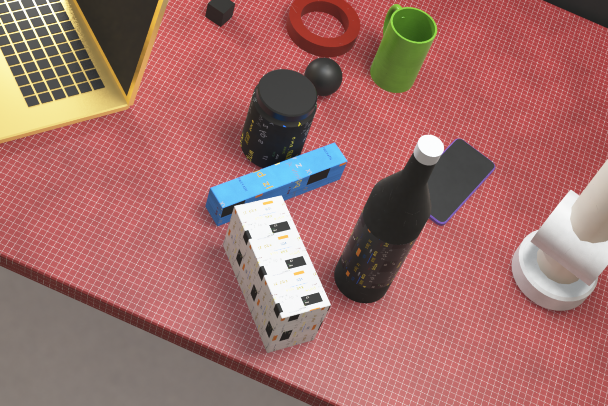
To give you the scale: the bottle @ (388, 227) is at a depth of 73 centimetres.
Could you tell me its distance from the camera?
73 centimetres.
